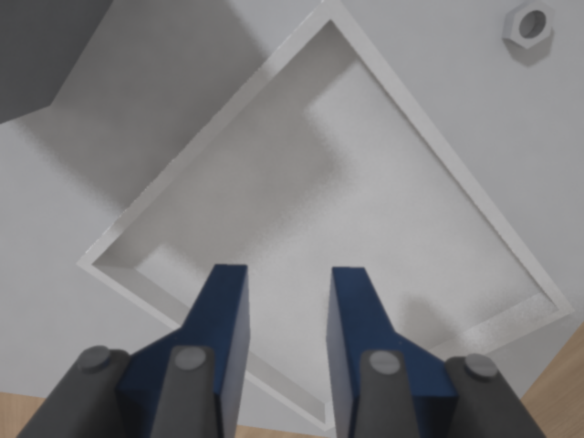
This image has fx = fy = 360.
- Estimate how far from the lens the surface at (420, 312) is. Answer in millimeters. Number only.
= 143
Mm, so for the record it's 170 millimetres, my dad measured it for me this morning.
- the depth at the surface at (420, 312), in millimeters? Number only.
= 170
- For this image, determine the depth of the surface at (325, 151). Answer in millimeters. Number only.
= 133
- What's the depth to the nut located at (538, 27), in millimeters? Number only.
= 111
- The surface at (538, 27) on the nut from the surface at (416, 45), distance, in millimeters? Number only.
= 36
